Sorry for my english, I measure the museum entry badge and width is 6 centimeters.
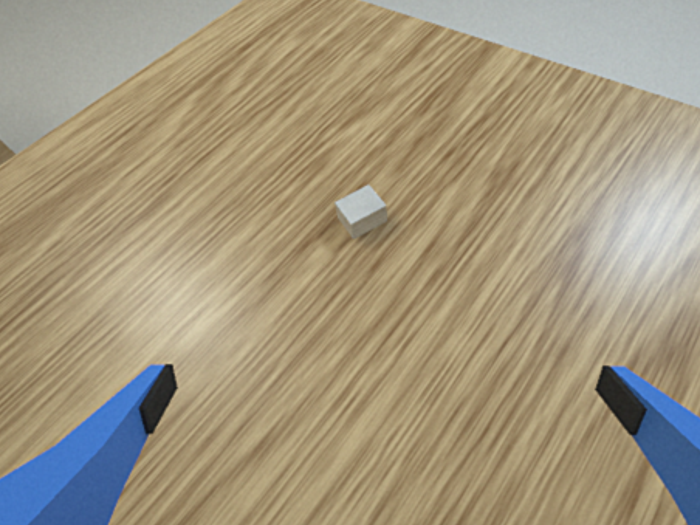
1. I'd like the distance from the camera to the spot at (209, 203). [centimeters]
Approximately 30.7 centimeters.
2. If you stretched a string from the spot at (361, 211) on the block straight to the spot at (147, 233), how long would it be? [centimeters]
I get 15.6 centimeters.
